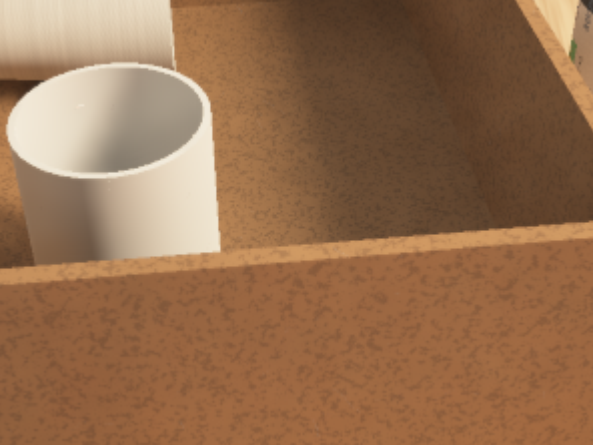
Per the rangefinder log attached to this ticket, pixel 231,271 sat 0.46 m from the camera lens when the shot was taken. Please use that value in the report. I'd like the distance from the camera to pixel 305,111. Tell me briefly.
The camera is 0.836 m from pixel 305,111.

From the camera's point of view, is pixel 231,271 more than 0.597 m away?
No

